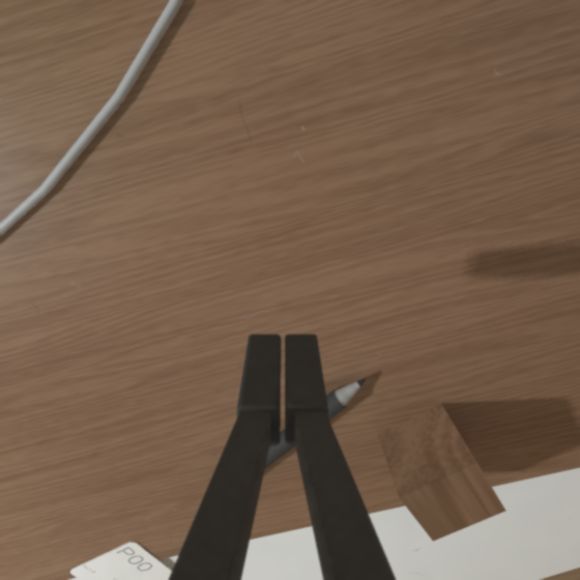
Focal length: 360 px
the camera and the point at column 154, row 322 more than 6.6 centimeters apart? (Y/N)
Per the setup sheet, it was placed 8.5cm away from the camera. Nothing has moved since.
Y
